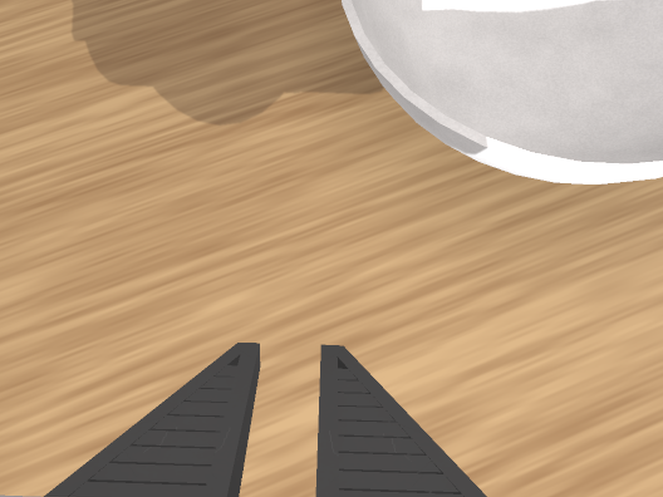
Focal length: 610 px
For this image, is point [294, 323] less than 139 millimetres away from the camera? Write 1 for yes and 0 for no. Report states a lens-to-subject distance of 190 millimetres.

0

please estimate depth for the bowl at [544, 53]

227 millimetres.

